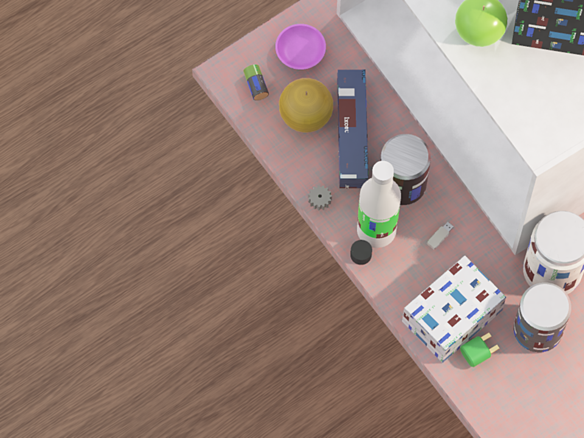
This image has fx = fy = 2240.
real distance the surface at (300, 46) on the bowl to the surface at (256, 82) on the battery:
0.1m.
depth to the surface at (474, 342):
3.31m.
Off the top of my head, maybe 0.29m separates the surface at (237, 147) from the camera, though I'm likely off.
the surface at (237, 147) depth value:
4.35m.
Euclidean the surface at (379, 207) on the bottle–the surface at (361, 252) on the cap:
0.13m.
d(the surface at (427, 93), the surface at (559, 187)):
0.35m.
